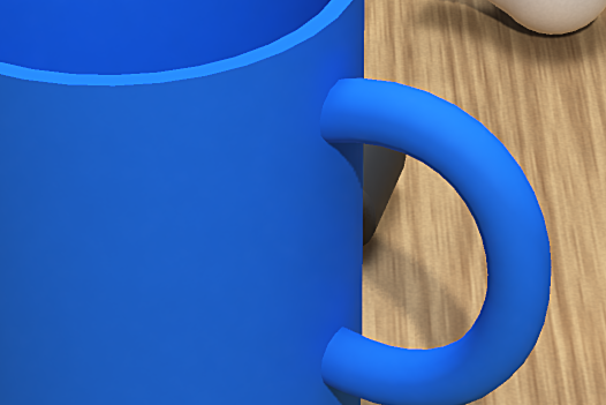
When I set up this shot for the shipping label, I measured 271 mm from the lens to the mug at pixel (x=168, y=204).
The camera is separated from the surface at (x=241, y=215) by 276 mm.
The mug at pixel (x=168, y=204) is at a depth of 271 mm.
